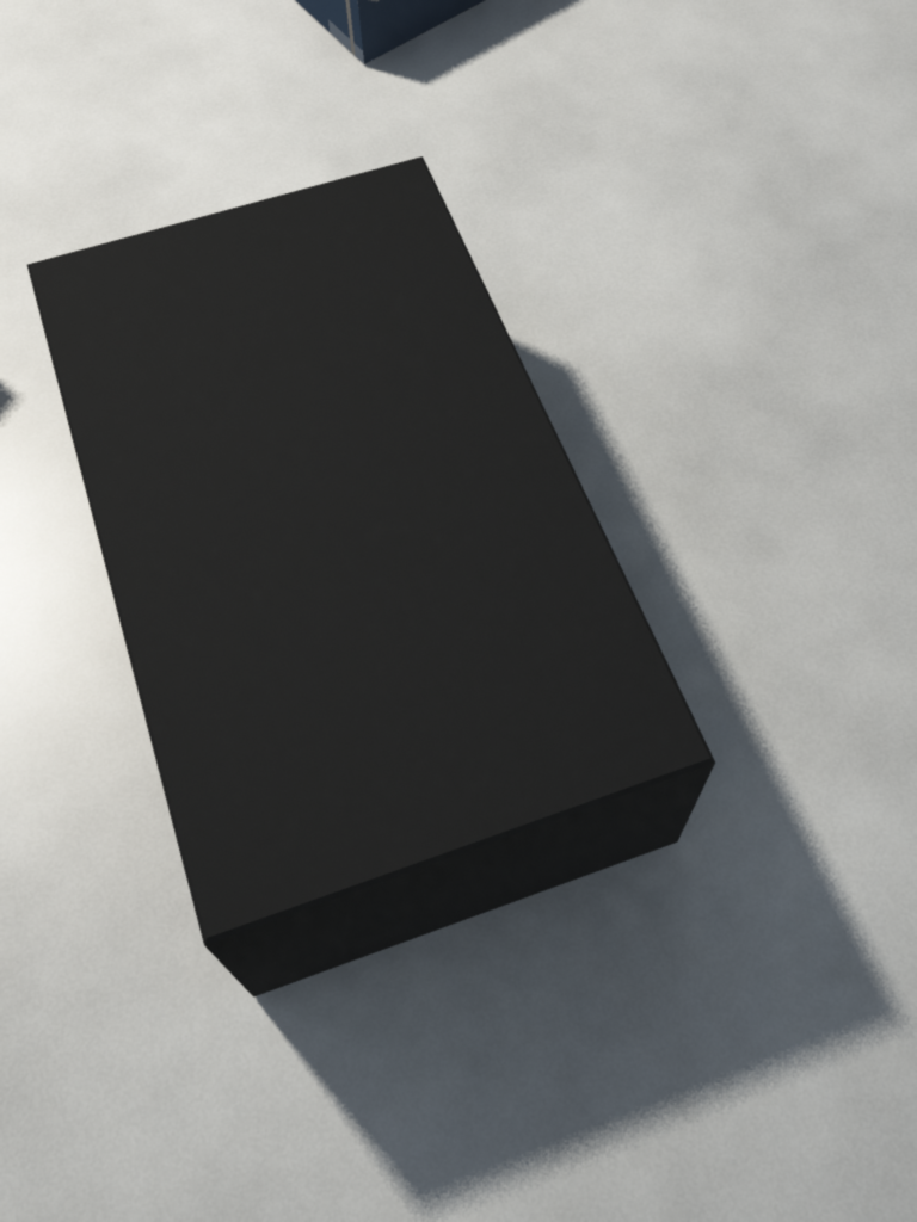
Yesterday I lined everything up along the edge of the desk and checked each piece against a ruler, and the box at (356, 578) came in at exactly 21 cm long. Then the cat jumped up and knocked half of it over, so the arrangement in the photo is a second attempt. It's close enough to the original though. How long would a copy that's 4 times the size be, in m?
0.84 m
